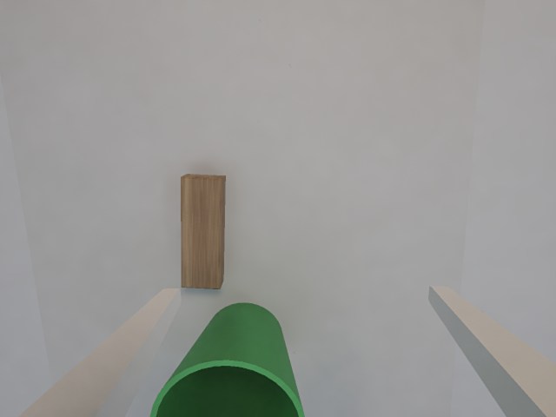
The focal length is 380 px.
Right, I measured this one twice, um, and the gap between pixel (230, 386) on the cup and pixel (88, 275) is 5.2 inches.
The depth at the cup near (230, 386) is 10.8 inches.
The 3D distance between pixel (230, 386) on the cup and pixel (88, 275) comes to 5.2 inches.
